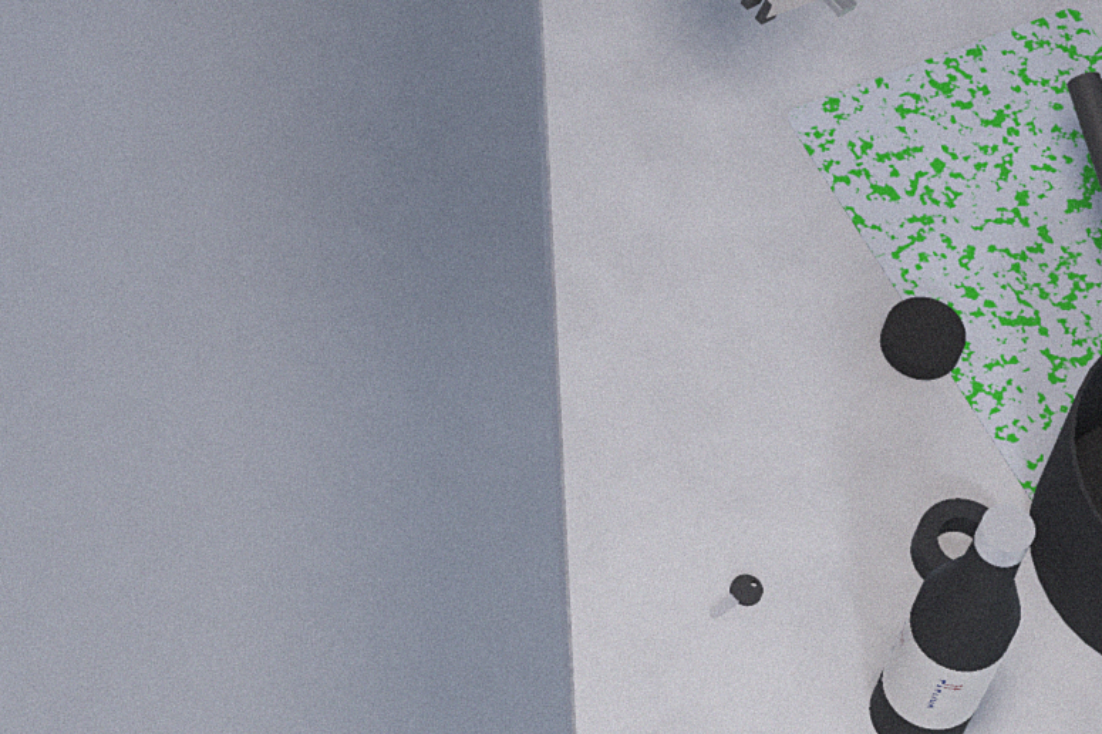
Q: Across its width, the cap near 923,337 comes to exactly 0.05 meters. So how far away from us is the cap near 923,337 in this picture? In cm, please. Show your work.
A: True span ≈ 5.0 cm (given)
Edges: (886, 320), (959, 356)
Apparent span = √((959 − 886)² + (356 − 320)²) = 81 px
Focal length ≈ 3520 px
Depth = focal length × true span / apparent span = 3520 × 5.0 / 81 = 217.3 cm
